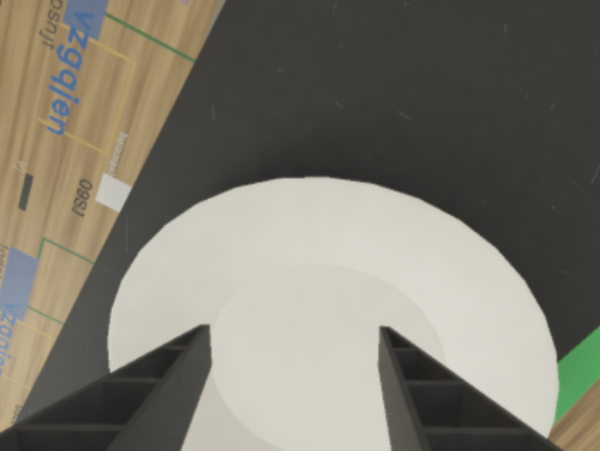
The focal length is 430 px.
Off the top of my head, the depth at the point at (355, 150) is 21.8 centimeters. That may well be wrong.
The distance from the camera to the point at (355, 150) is 19.4 centimeters.
